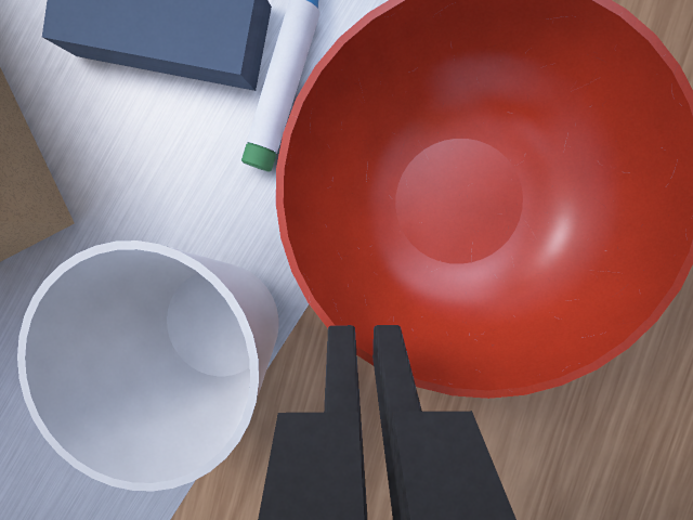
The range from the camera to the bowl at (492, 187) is 19.6 cm.
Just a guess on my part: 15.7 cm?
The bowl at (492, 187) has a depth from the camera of 19.6 cm.
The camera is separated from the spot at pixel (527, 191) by 19.5 cm.
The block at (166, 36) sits 18.9 cm from the camera.
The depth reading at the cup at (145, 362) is 19.9 cm.
